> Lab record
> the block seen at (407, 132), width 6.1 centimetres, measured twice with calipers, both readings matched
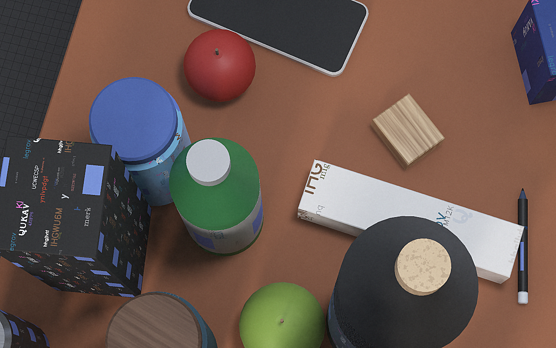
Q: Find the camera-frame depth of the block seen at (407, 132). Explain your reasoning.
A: Physical size = 6.1 cm (from the question)
Edge pixels: (387, 147), (427, 115)
Apparent size = √((427 - 387)² + (147 - 115)²) = 51 px
Focal length ≈ 1050 px
Depth = focal length · physical size / apparent size = 1050 · 6.1 / 51 = 125.6 cm
